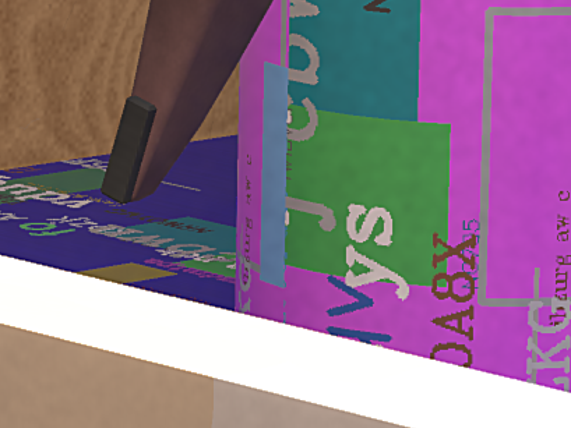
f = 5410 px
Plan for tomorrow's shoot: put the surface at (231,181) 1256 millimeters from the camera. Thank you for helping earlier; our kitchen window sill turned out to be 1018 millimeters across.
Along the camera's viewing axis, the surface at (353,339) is 943 millimeters out.
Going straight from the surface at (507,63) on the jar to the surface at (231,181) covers 331 millimeters.
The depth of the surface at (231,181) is 1254 millimeters.
